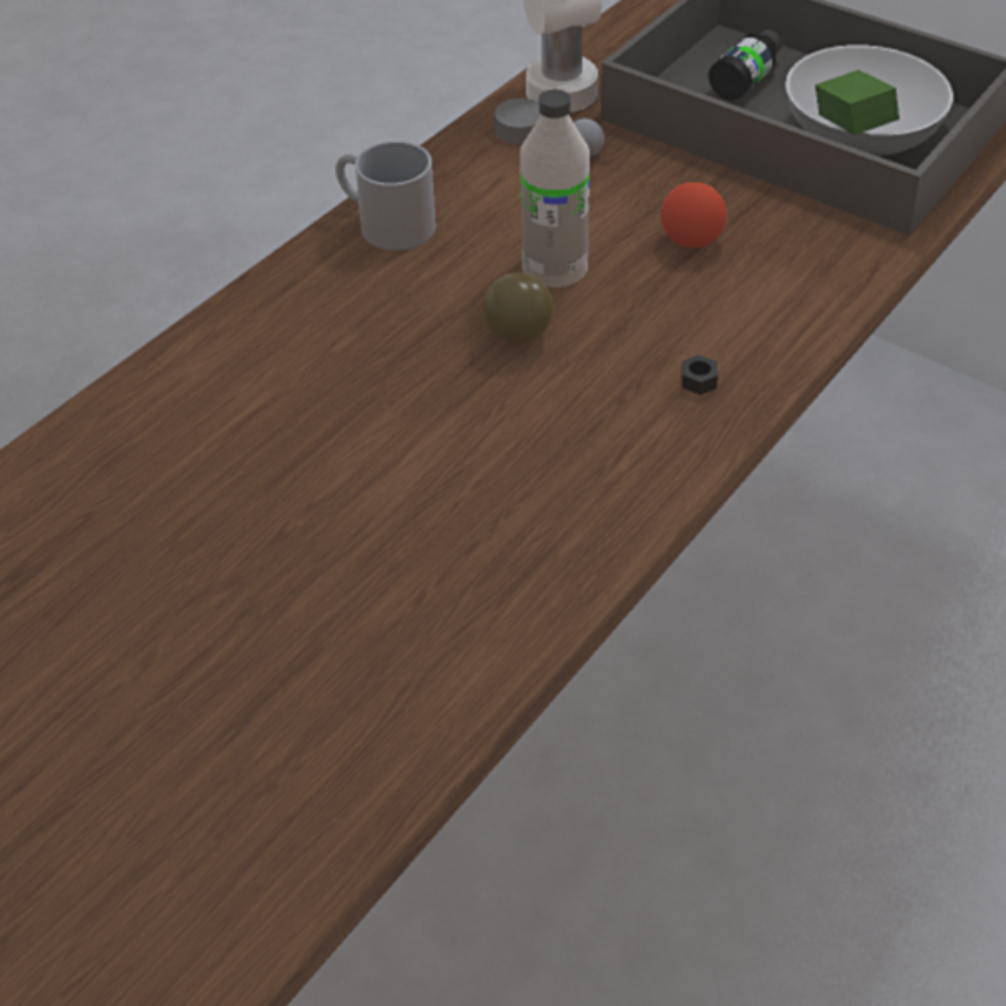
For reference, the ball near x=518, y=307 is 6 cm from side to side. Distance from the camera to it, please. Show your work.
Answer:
True span = 6.0 cm, as given
Edge pixels: (483, 307), (551, 307)
Span in the image = 551 - 483 = 68 px
Focal length ≈ 1600 px
Depth = focal length * true span / span in the image = 1600 * 6.0 / 68 = 141.2 cm
